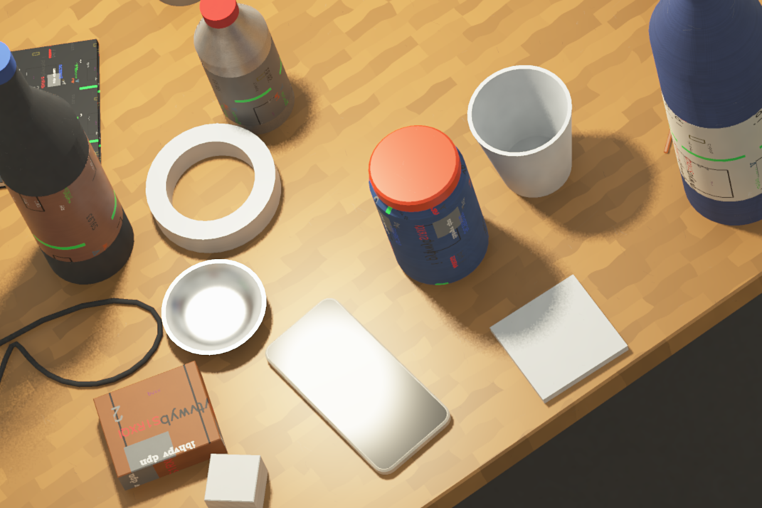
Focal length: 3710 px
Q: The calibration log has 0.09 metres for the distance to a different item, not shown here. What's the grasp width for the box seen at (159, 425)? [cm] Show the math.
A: Depth ≈ 296.4 cm
Edge pixels: (107, 445), (211, 406)
Size in pixels = √((211 - 107)² + (445 - 406)²) = 111 px
True size = depth × size in pixels / focal length = 296.4 × 111 / 3710 = 8.9 cm
